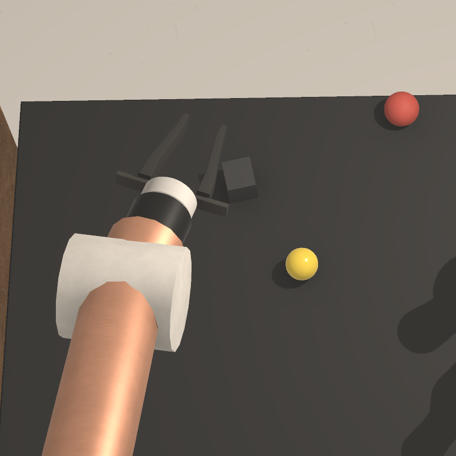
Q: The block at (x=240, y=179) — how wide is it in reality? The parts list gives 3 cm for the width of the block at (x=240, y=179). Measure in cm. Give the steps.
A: True size ~ 3.0 cm (as stated)
Answer: 3.0 cm
